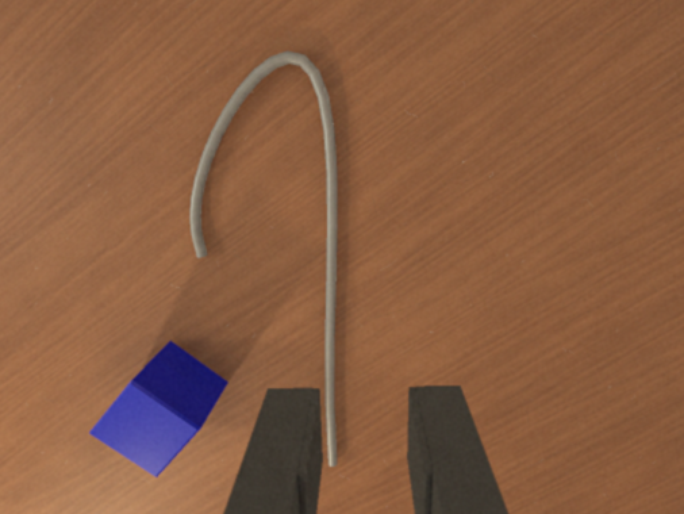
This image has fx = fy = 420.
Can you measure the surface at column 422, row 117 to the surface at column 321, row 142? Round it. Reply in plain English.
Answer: Straight-line distance, the surface at column 422, row 117 to the surface at column 321, row 142: 5 cm.
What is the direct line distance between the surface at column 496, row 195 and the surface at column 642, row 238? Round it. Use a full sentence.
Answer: The straight-line distance between the surface at column 496, row 195 and the surface at column 642, row 238 is 8 cm.
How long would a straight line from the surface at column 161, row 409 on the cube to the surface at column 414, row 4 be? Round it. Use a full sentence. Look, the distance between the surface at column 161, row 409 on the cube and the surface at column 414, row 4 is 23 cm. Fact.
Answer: From the surface at column 161, row 409 on the cube to the surface at column 414, row 4 it is 23 cm.
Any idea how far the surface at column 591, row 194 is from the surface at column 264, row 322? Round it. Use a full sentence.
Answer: The segment joining the surface at column 591, row 194 and the surface at column 264, row 322 has a length of 19 cm.
